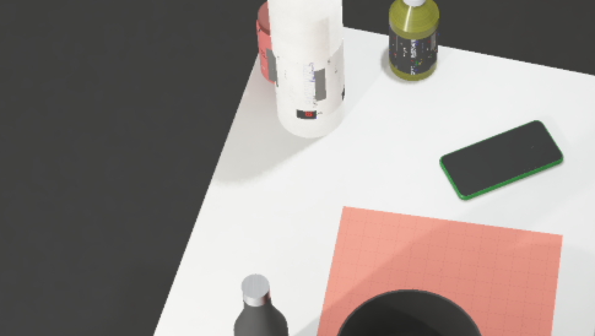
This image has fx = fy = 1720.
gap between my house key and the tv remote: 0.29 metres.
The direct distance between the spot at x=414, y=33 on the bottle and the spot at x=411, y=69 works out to 0.07 metres.
